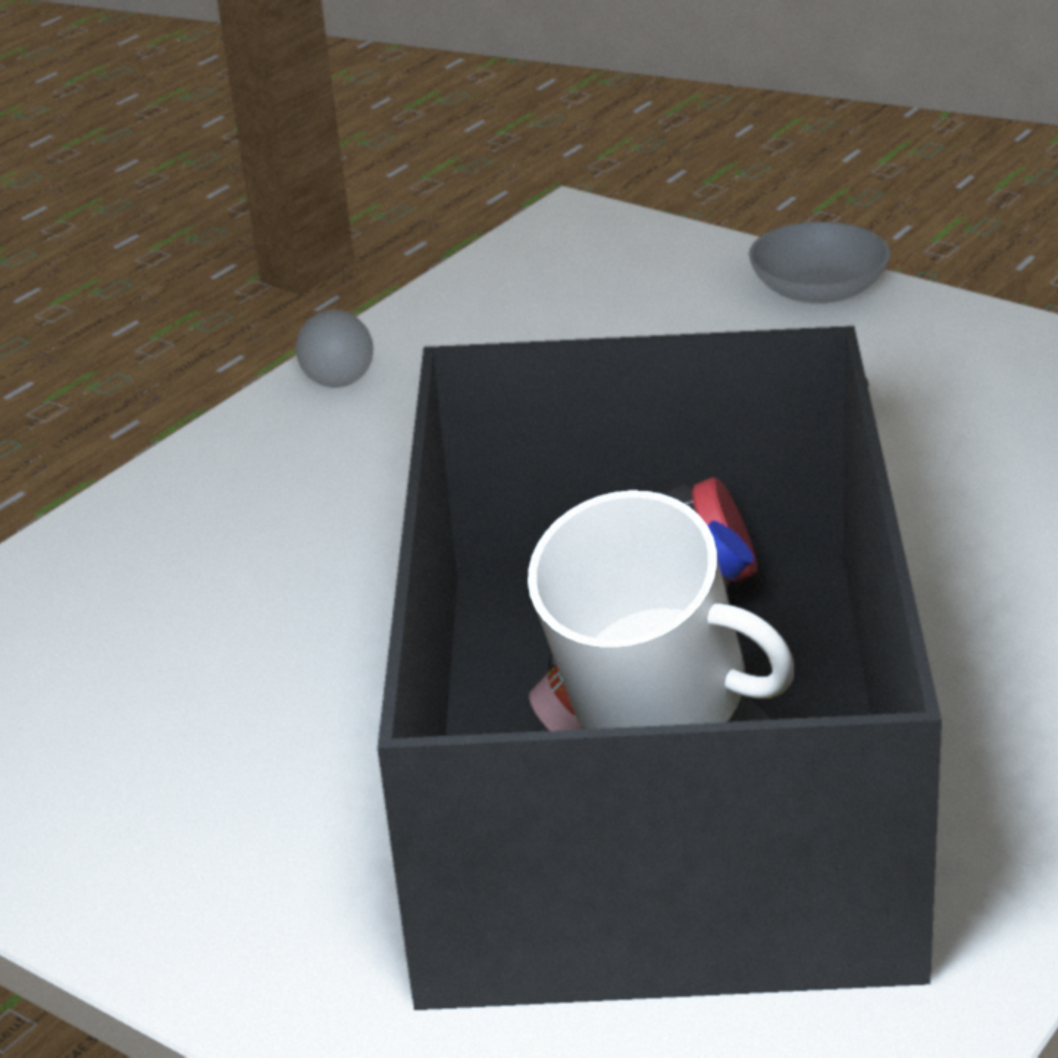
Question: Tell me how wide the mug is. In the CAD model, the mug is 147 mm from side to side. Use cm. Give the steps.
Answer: Real span = 14.7 cm (from the question)
There's nothing to calculate: the width is 14.7 cm.
